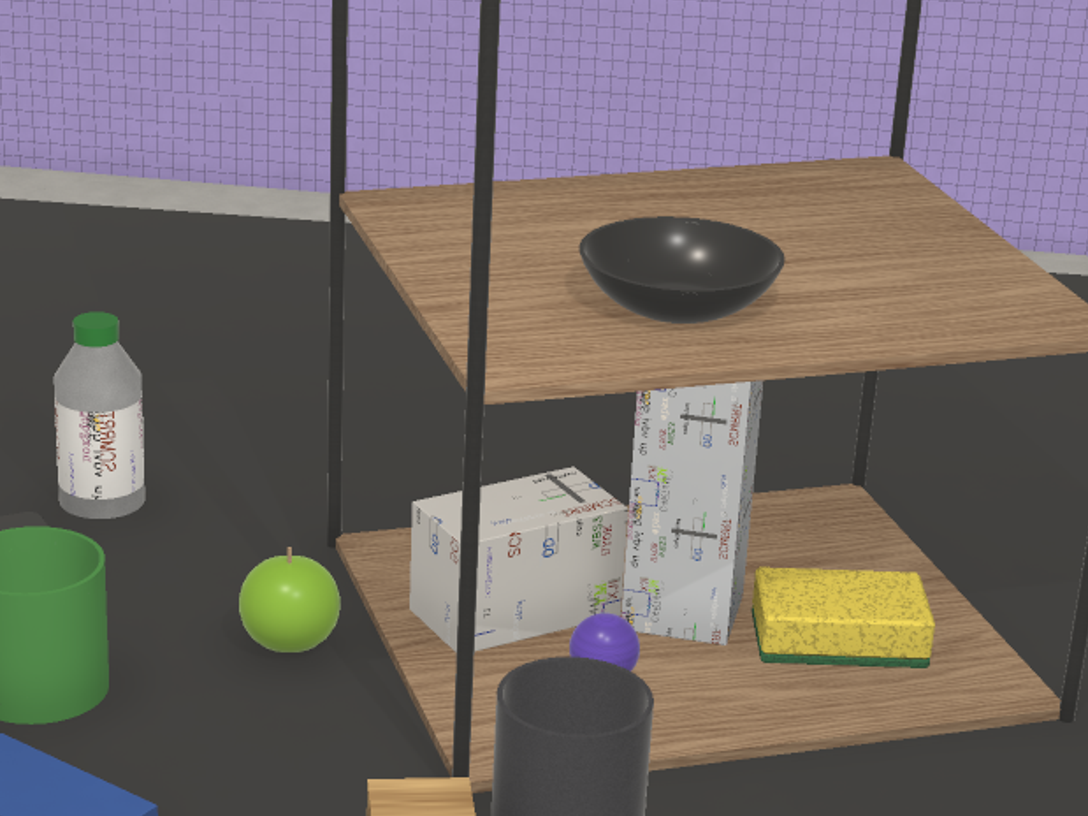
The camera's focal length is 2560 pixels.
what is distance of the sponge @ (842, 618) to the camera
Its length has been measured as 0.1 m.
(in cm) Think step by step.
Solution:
True size = 10.0 cm (from the question)
Opposite edges: (752, 614), (933, 620)
Size in the image = sqrt((933 - 752)^2 + (620 - 614)^2) = 181 px
Distance = focal length * true size / size in the image = 2560 * 10.0 / 181 = 141.4 cm
